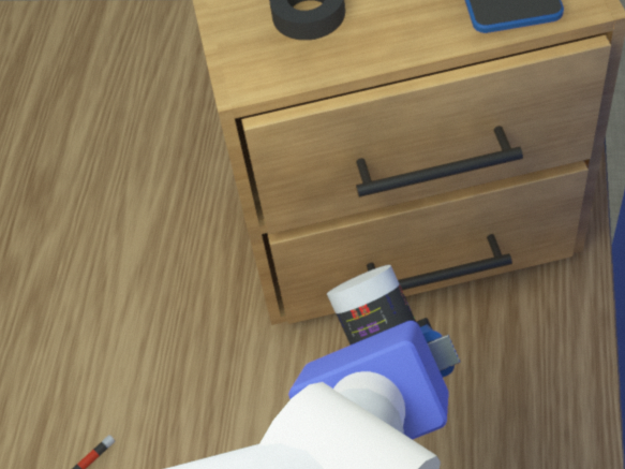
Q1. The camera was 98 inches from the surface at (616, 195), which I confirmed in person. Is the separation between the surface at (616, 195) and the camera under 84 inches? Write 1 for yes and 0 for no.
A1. 0

